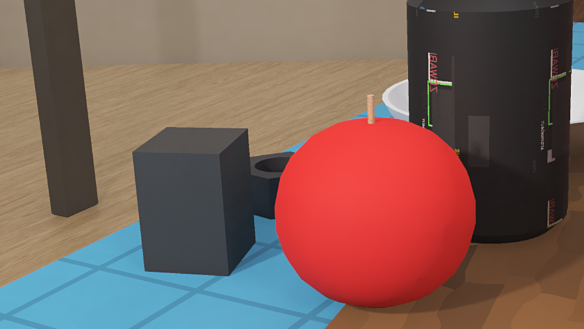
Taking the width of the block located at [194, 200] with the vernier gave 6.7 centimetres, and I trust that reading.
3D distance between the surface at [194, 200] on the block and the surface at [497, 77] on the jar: 17.1 centimetres
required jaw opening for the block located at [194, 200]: 6.7 centimetres
